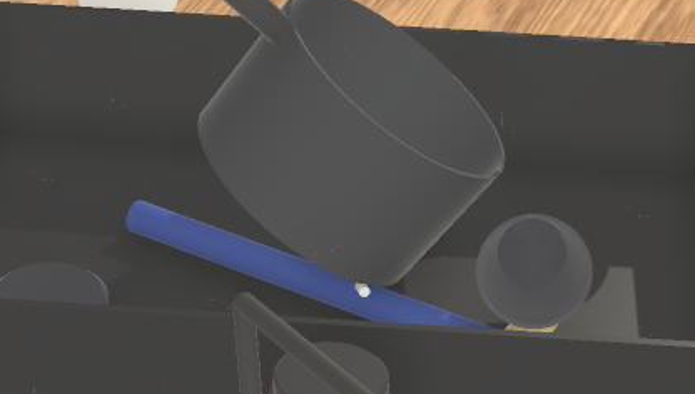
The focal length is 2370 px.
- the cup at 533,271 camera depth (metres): 1.74
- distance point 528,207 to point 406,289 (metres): 0.15
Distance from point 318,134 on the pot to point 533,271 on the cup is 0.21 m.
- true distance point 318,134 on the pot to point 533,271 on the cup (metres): 0.21
